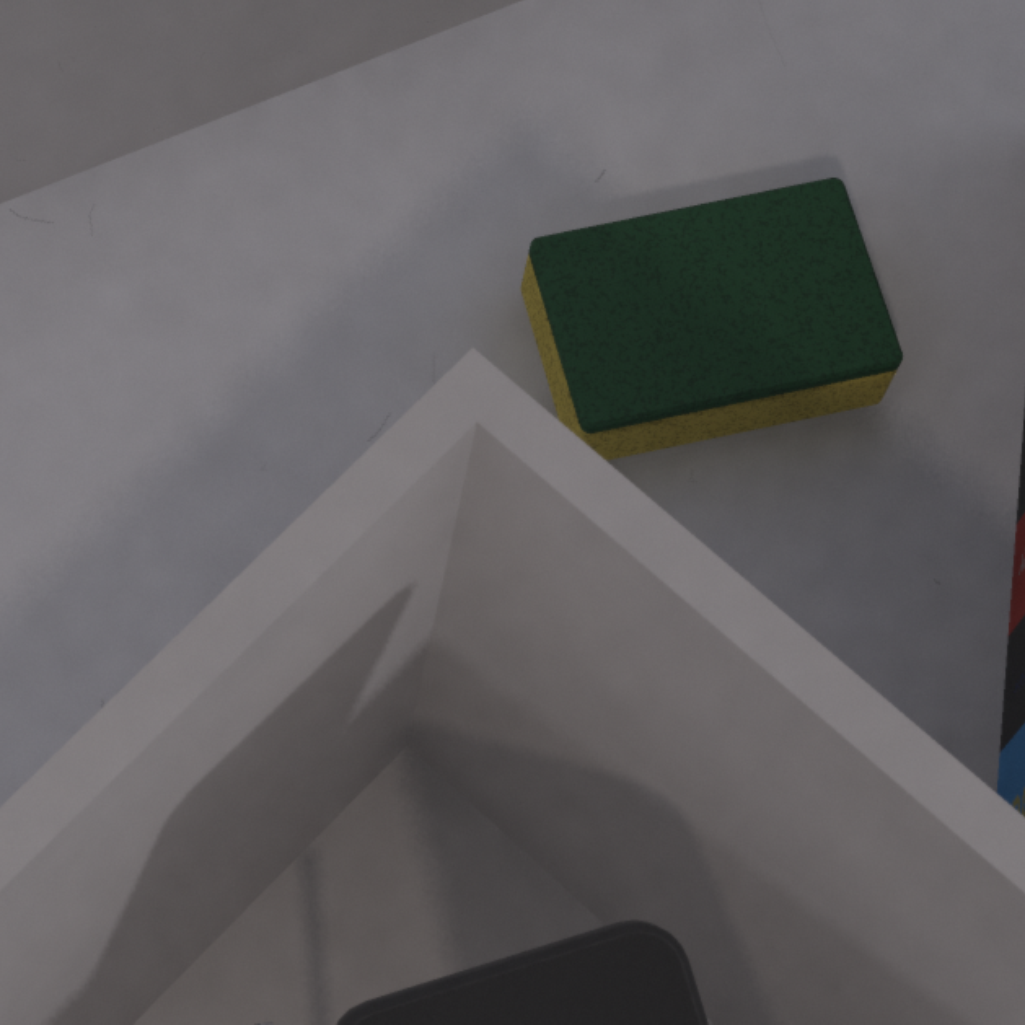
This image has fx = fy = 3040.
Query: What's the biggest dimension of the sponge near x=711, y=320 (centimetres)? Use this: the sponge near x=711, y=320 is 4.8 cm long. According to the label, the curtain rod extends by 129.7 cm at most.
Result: 4.8 cm
